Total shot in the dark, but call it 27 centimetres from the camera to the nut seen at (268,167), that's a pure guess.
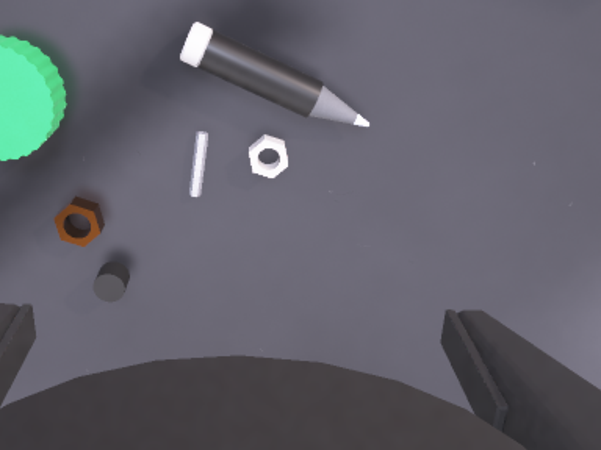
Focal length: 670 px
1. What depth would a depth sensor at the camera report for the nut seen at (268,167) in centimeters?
30 cm
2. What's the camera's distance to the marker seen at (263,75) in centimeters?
27.2 cm
